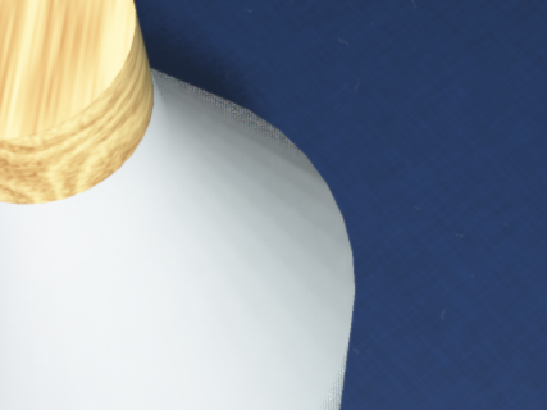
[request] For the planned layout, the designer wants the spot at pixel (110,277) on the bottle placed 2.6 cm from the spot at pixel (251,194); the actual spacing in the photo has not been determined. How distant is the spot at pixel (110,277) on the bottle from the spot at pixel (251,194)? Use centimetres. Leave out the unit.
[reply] 3
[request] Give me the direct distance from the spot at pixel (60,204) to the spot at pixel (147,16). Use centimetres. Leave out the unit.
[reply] 38.9
